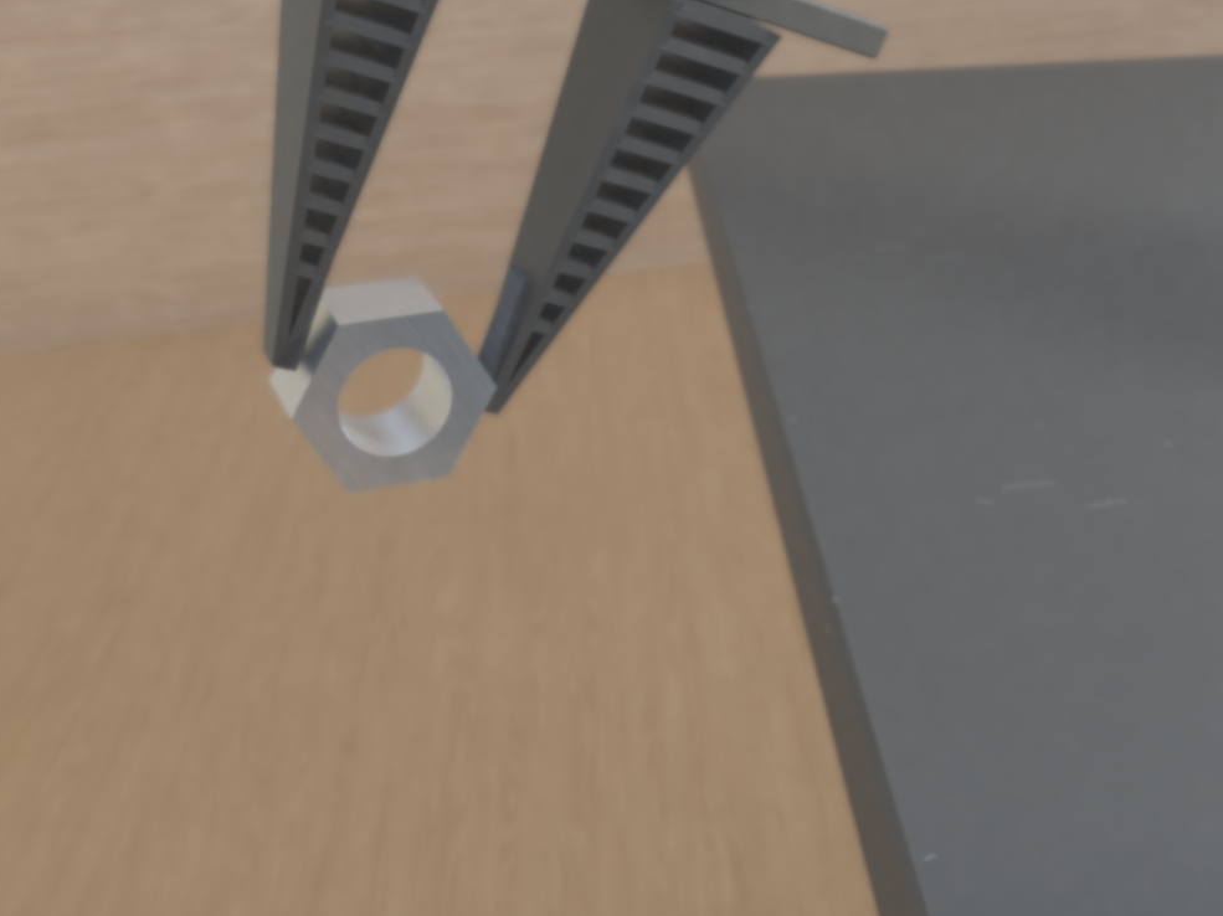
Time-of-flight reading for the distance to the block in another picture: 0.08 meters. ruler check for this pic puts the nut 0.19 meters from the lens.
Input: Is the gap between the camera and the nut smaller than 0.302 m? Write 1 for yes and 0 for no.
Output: 1
